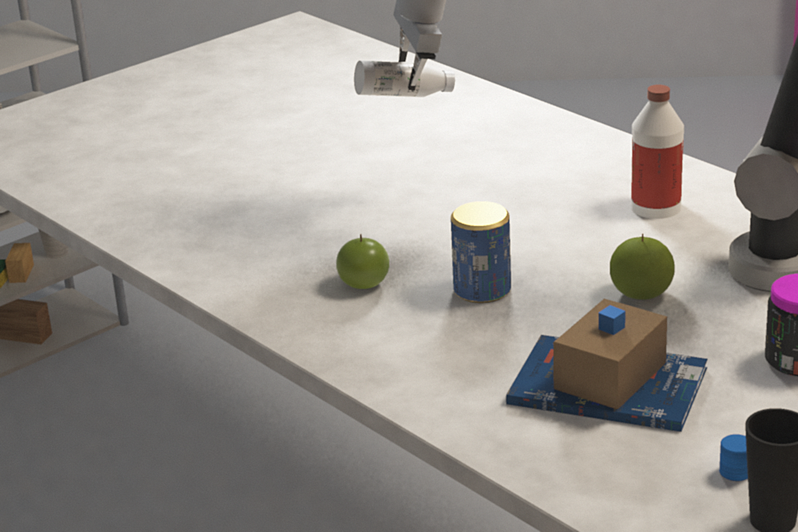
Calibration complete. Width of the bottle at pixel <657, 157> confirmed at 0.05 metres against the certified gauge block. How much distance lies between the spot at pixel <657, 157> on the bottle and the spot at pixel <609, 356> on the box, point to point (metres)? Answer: 0.36
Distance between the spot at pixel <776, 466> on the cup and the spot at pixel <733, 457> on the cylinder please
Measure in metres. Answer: 0.09
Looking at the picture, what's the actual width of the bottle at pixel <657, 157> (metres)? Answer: 0.05
